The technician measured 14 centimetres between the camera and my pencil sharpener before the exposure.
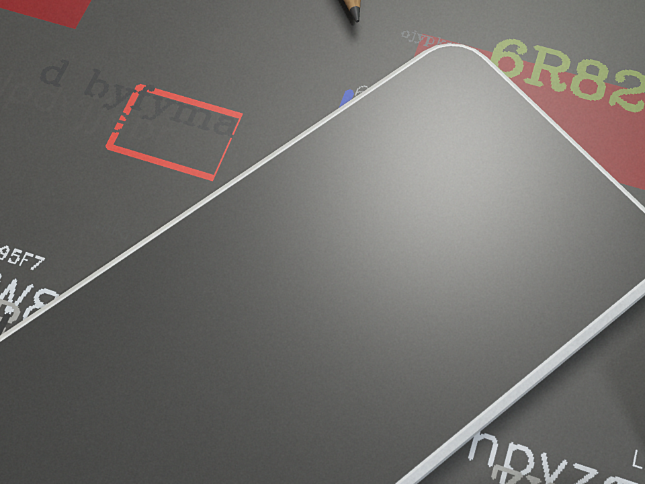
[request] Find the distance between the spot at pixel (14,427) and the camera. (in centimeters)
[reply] Around 18.2 centimetres.
